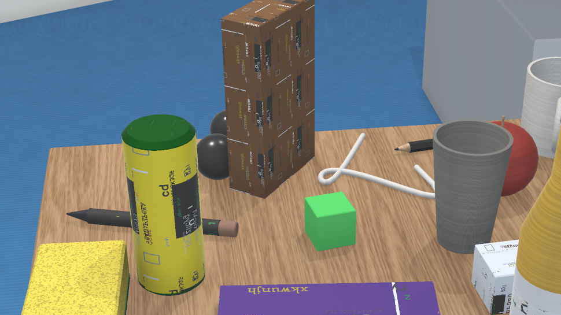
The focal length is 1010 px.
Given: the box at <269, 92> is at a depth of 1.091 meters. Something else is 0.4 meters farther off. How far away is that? It works out to 1.491 meters.
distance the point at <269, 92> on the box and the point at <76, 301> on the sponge It comes to 0.324 meters.
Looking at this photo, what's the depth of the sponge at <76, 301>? It's 0.896 meters away.
